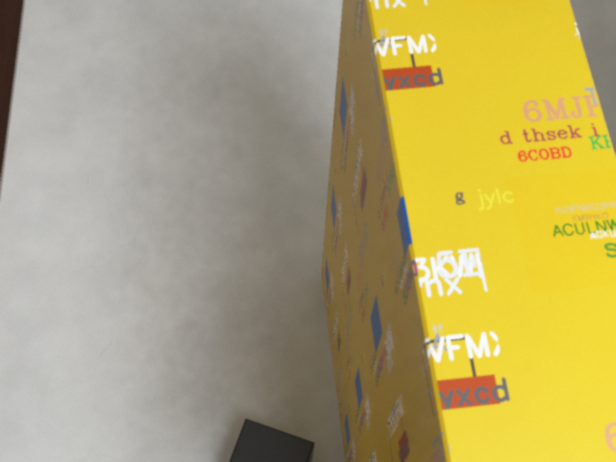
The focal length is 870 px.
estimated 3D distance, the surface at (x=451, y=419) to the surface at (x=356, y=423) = 19 centimetres
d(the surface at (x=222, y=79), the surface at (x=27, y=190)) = 13.7 centimetres
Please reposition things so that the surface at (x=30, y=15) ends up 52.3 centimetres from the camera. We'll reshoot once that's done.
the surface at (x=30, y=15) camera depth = 56.5 centimetres
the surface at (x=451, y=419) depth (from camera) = 18.2 centimetres
